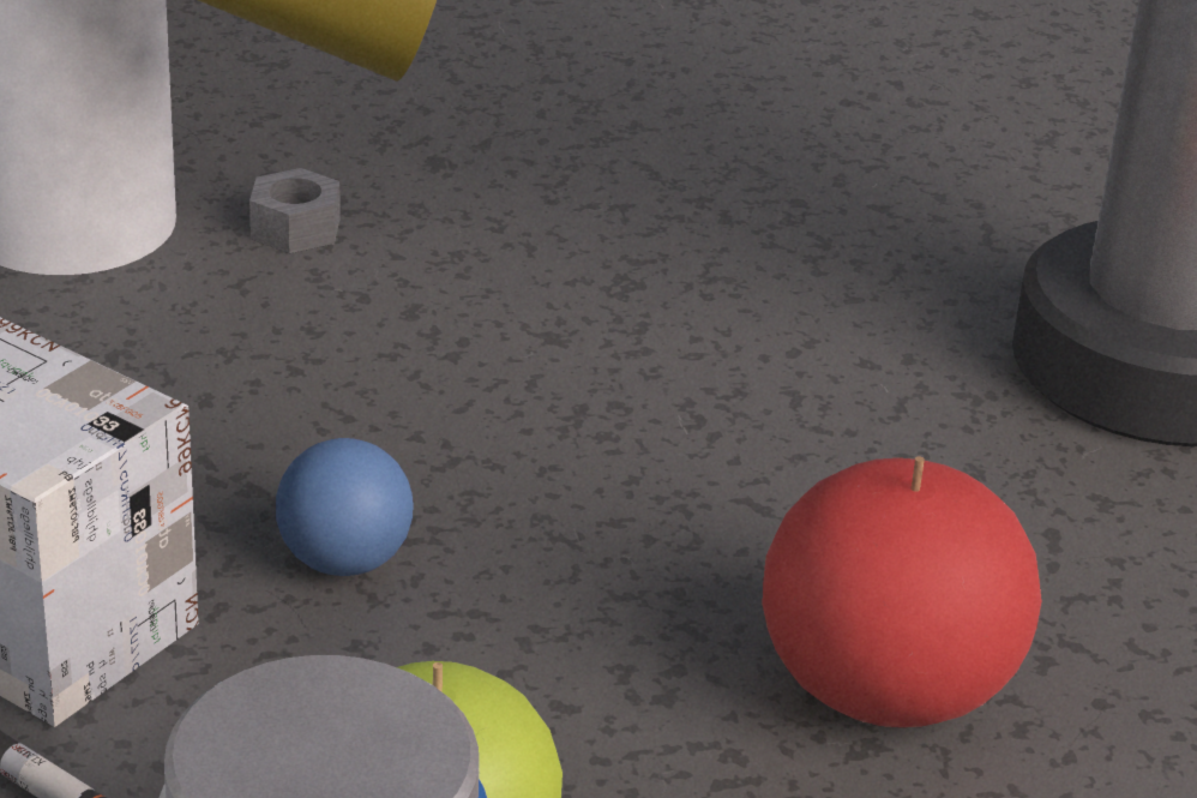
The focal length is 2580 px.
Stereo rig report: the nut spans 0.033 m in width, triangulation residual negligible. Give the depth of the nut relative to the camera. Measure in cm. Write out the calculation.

Actual span = 3.3 cm (given)
Endpoints: (250, 210), (338, 210)
Apparent span = 338 - 250 = 88 px
Distance = focal length * actual span / apparent span = 2580 * 3.3 / 88 = 96.8 cm
